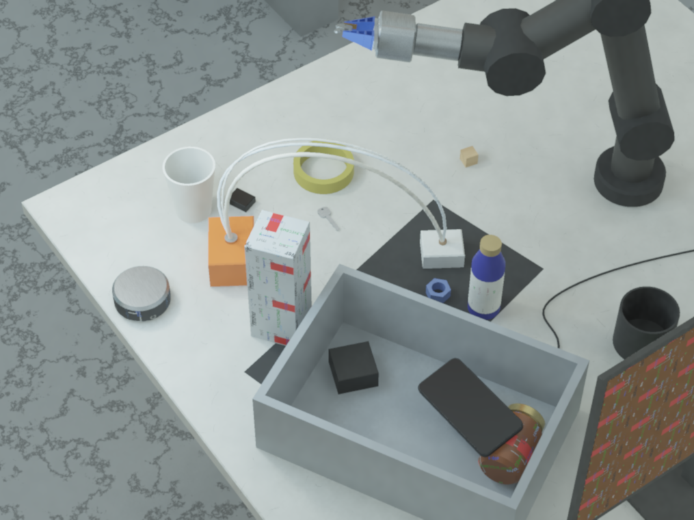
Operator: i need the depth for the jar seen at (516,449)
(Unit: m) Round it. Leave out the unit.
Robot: 2.2
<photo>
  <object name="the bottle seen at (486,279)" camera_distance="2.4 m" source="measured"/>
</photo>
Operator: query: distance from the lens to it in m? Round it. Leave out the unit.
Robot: 2.4
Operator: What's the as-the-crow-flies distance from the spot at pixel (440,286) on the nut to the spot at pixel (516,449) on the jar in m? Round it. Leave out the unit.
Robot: 0.4
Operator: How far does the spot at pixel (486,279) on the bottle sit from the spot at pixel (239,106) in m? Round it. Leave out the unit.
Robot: 0.6
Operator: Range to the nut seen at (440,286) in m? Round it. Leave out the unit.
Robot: 2.5
